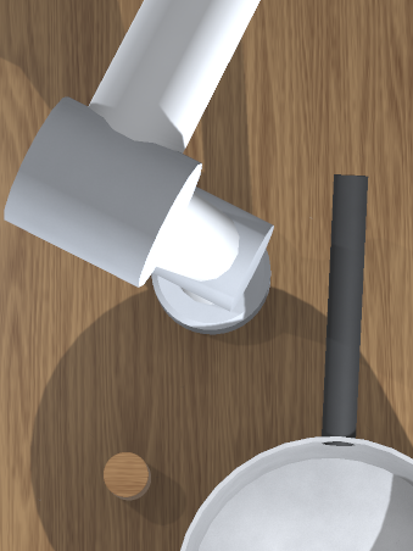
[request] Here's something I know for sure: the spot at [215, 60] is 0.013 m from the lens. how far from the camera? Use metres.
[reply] That 0.013 m doesn't fit this picture. I'd estimate 1.25 m.
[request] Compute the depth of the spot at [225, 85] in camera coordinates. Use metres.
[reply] roughly 1.94 m
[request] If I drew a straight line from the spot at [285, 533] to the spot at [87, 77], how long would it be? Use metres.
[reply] roughly 0.34 m
